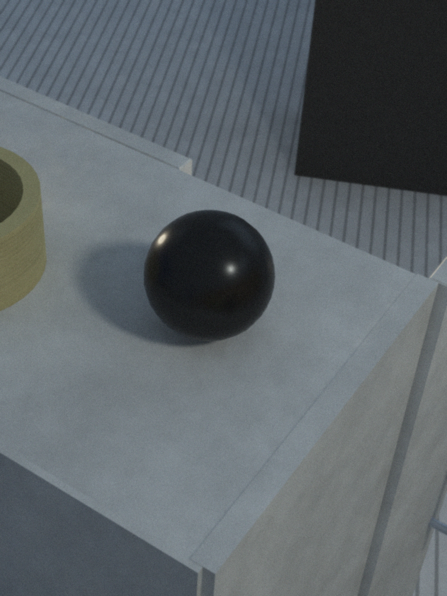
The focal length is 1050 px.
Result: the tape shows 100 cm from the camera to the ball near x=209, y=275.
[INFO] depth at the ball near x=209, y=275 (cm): 100
